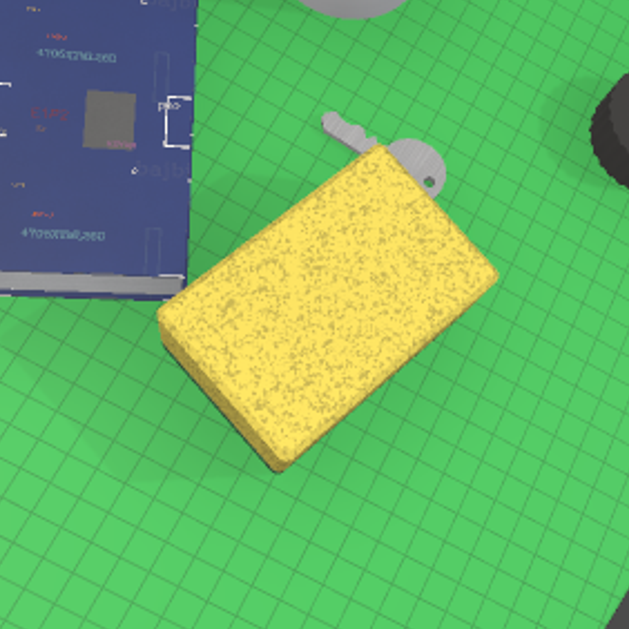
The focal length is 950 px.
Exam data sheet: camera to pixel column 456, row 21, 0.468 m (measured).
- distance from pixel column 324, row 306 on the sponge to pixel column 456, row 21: 0.186 m.
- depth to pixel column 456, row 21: 0.468 m.
